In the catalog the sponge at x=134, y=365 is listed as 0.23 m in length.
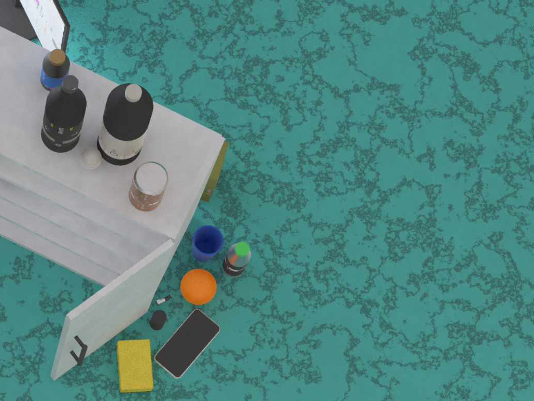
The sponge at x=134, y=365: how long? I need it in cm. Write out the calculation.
Physical span = 23.0 cm (given)
No estimate is needed, so the answer is 23.0 cm.
